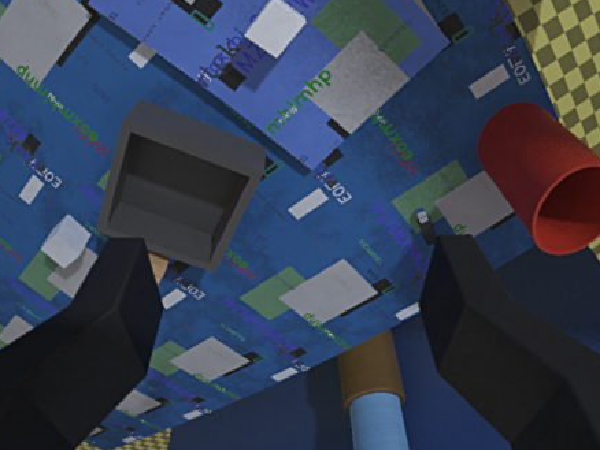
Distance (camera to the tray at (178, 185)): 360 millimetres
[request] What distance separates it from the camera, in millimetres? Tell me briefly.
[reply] Depth: 360 millimetres.
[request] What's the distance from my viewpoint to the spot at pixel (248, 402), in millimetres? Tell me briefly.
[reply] 800 millimetres.
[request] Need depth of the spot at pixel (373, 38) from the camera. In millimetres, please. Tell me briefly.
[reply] It's 285 millimetres away.
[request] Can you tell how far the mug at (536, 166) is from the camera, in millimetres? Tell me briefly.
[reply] 265 millimetres from the camera.
